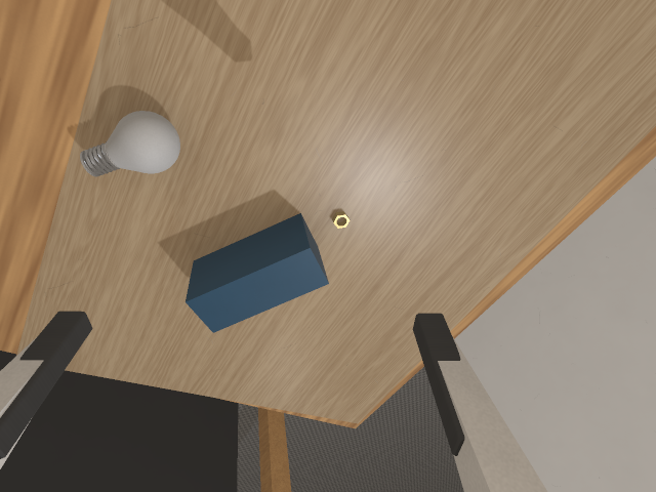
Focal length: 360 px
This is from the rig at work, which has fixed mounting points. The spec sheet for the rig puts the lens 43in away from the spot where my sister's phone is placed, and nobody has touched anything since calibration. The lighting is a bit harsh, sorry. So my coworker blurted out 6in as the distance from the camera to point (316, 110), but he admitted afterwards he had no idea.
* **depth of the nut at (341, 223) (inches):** 10
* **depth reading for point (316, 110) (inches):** 8
